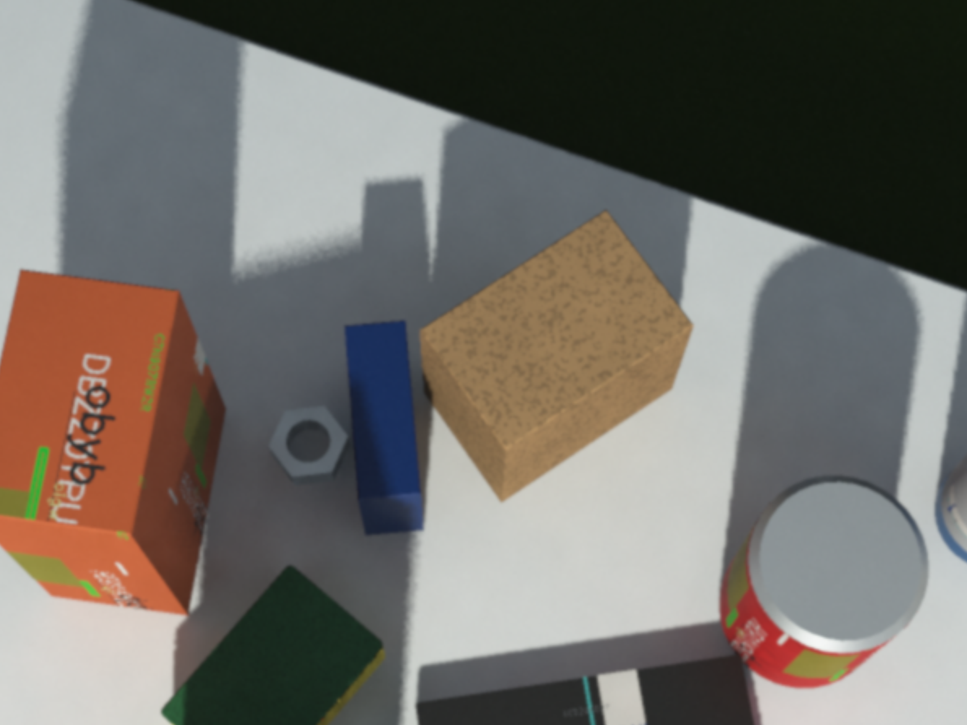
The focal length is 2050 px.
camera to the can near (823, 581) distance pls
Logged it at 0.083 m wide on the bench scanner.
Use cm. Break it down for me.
Real span ~ 8.3 cm (given)
Opposite edges: (762, 514), (880, 649)
Apparent span = sqrt((880 - 762)**2 + (649 - 514)**2) = 179 px
Depth = focal length * real span / apparent span = 2050 * 8.3 / 179 = 95.1 cm
